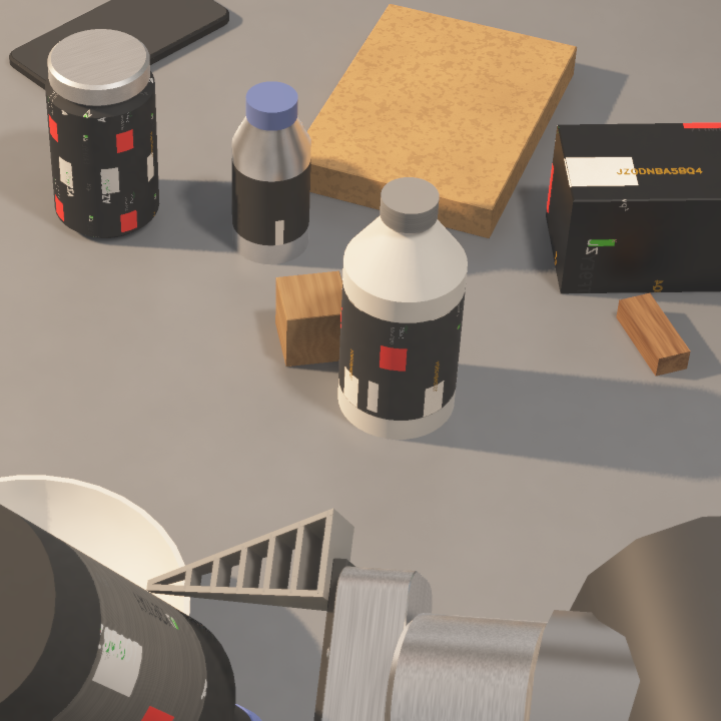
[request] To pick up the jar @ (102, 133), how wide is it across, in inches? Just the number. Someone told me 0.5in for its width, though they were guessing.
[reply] 2.5
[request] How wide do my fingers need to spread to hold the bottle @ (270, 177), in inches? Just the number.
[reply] 1.8
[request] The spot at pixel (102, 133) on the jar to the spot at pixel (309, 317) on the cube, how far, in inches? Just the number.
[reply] 6.6
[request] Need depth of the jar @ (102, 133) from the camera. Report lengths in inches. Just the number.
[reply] 48.5
